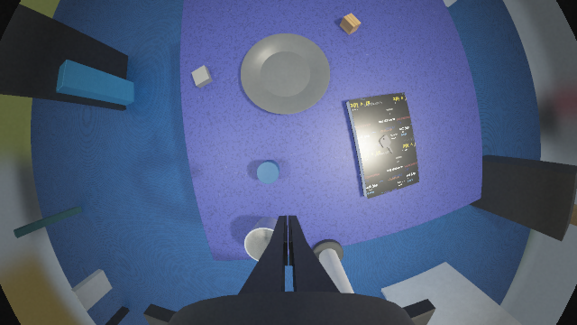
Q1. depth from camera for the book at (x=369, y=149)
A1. Approximately 44.4 centimetres

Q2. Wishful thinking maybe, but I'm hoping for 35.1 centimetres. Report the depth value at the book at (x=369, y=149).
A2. Approximately 44.4 centimetres

